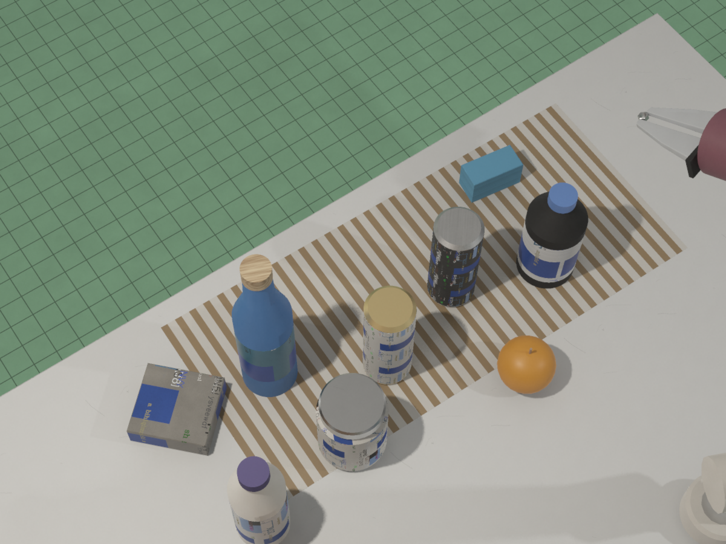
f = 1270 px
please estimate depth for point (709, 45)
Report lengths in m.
2.42 m
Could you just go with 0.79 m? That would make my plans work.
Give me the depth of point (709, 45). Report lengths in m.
2.42 m
